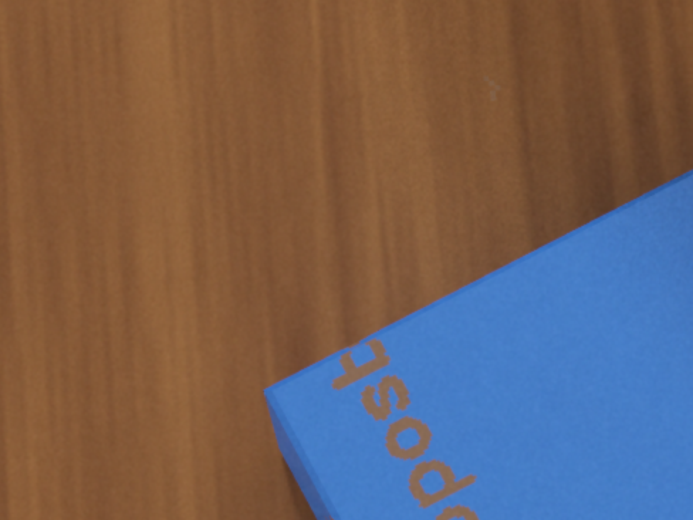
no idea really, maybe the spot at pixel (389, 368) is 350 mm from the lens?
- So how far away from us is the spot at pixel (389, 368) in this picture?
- About 392 mm.
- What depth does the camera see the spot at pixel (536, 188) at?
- About 427 mm.
